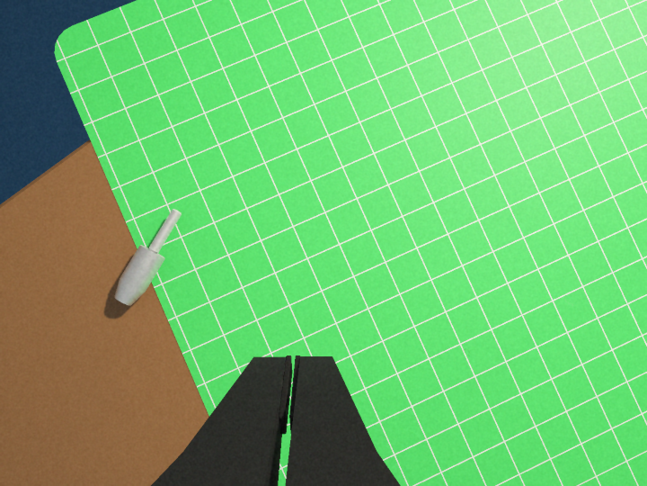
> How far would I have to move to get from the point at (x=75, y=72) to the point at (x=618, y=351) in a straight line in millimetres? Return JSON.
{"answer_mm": 242}
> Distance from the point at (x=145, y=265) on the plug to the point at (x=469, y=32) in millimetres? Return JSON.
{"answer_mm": 159}
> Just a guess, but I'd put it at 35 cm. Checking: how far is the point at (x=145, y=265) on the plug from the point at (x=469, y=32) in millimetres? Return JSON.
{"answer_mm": 159}
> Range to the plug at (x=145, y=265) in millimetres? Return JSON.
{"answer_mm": 200}
